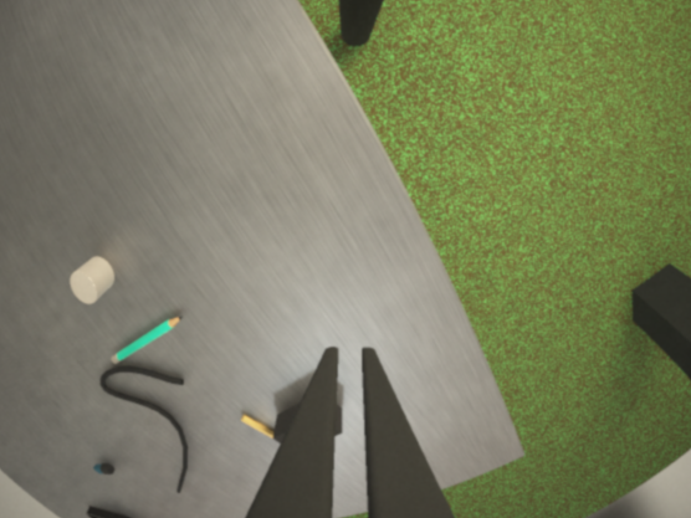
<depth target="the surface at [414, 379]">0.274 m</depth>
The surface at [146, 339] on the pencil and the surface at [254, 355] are 0.092 m apart.
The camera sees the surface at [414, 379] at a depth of 0.274 m.
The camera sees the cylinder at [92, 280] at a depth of 0.208 m.
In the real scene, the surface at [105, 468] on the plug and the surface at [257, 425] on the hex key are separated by 0.291 m, point to point.
